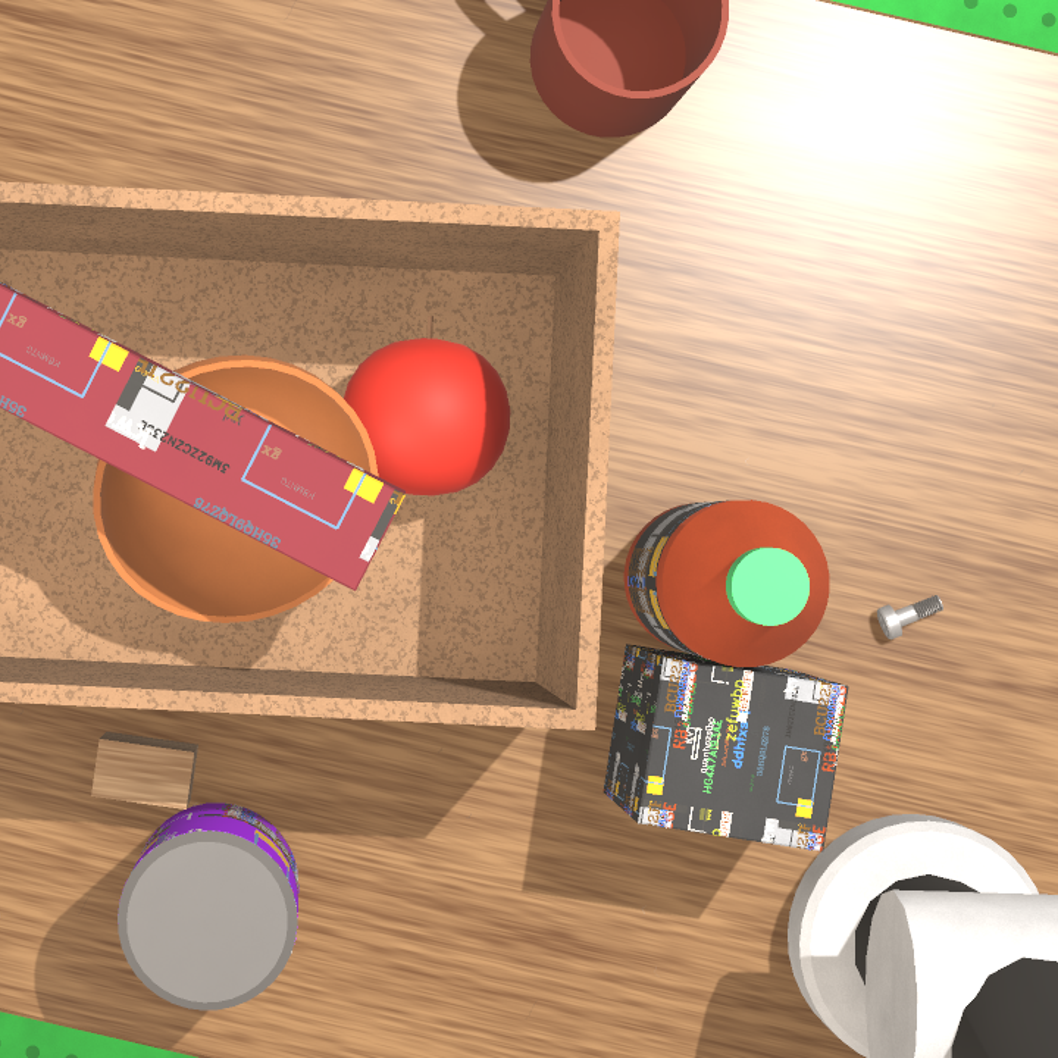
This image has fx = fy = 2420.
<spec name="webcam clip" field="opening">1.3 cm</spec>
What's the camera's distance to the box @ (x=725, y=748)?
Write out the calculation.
Real span ≈ 6.8 cm
Endpoints: (711, 833), (737, 667)
Span in pixels = √((737 - 711)² + (833 - 667)²) = 168 px
Depth = focal length · real span / span in pixels = 2420 · 6.8 / 168 = 98.0 cm
